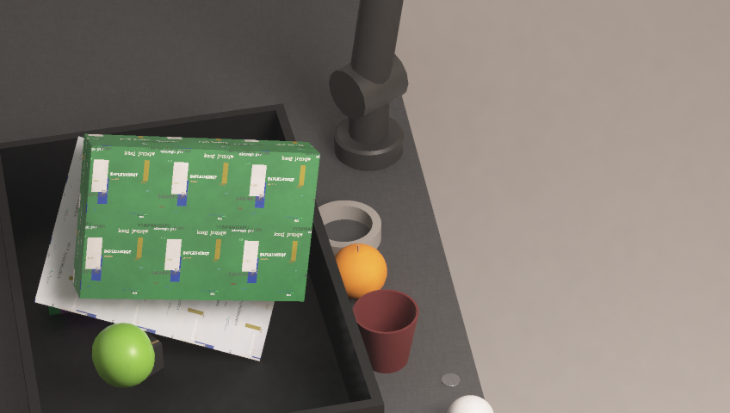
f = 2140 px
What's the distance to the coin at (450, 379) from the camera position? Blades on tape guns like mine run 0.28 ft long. That's 9 ft.
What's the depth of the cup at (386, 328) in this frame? Maybe 9 ft.
